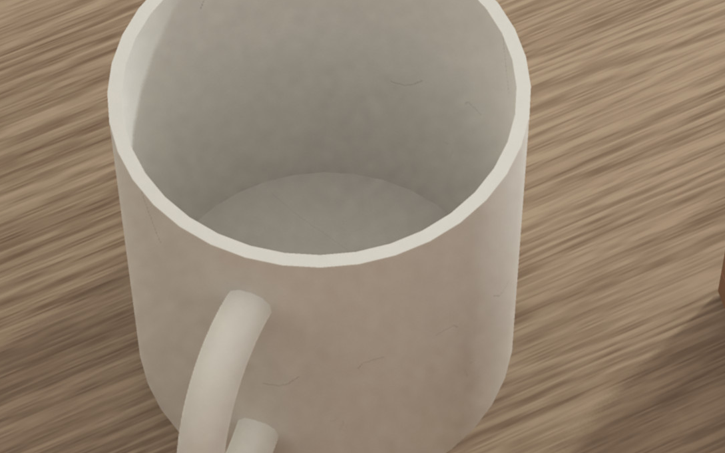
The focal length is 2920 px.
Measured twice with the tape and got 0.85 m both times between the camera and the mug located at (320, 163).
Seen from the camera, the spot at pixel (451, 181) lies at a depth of 0.831 m.
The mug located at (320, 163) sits 0.85 m from the camera.
